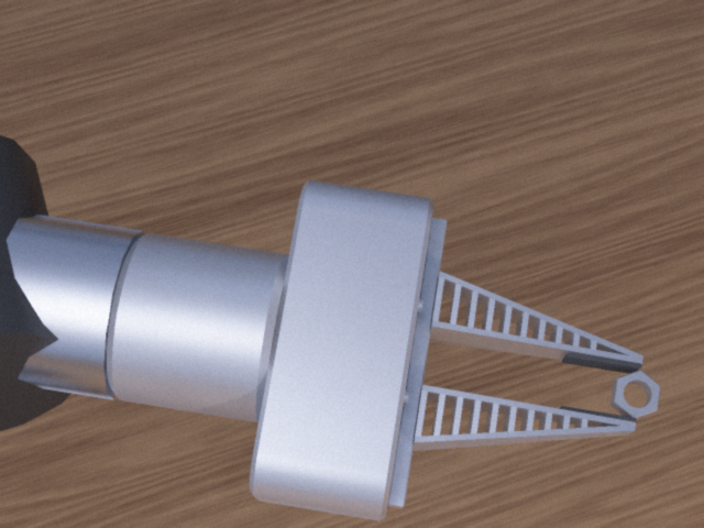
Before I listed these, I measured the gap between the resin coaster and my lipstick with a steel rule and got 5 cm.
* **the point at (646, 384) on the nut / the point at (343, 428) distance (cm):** 12
